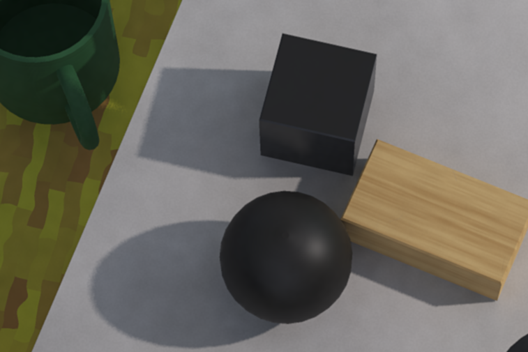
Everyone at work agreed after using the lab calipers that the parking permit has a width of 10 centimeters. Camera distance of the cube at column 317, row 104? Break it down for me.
Actual size: about 4.4 cm
Edges: (266, 92), (367, 115)
Size in pixels = sqrt((367 - 266)^2 + (115 - 92)^2) = 104 px
Focal length: about 2270 px
Depth = focal length * actual size / size in pixels = 2270 * 4.4 / 104 = 96.0 cm
